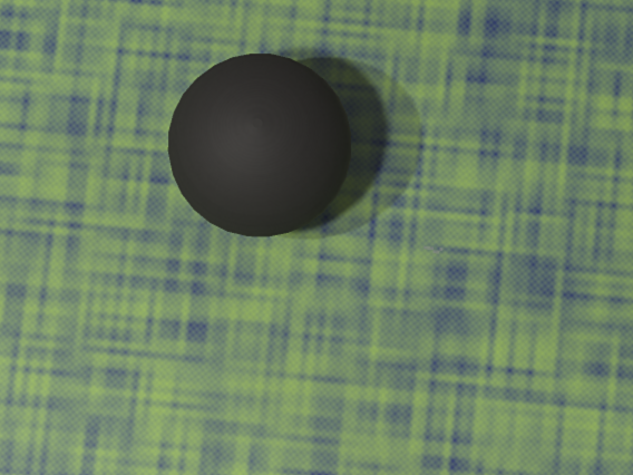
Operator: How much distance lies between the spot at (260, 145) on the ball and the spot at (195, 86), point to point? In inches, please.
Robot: 0.9
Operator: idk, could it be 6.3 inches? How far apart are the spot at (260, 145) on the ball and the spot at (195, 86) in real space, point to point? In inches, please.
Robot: 0.9
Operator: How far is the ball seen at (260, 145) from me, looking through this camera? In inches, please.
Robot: 24.3
